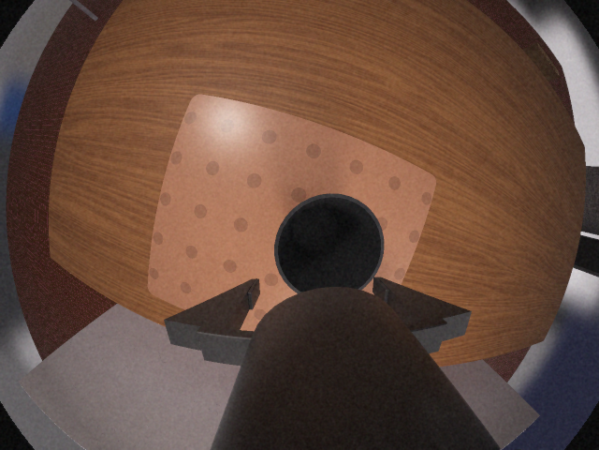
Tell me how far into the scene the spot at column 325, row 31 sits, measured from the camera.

236 mm

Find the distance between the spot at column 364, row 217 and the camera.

180 mm

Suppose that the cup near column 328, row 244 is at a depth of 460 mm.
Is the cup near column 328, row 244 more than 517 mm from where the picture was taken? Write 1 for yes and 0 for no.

0

